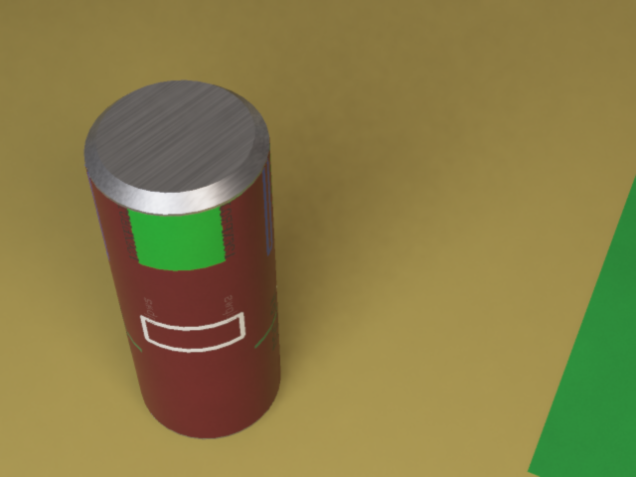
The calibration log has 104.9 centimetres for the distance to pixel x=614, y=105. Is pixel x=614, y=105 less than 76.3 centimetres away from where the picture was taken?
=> no
